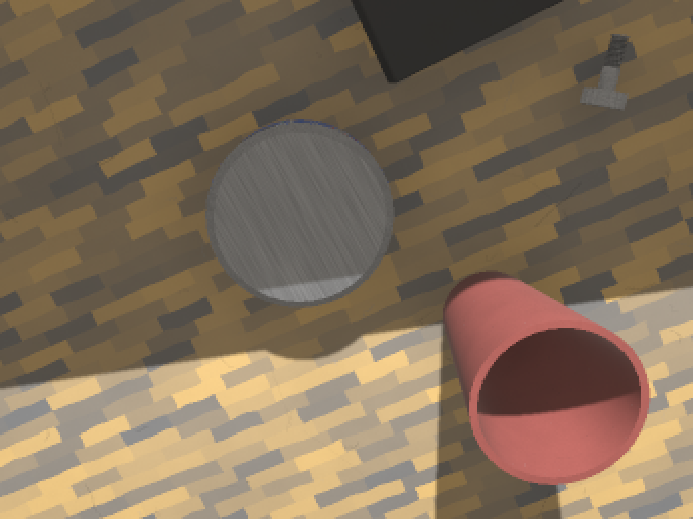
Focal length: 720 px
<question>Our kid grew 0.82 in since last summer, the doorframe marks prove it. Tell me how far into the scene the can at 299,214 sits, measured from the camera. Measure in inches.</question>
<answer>12.6 in.</answer>
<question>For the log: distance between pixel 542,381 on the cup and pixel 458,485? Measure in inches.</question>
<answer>3.7 in.</answer>
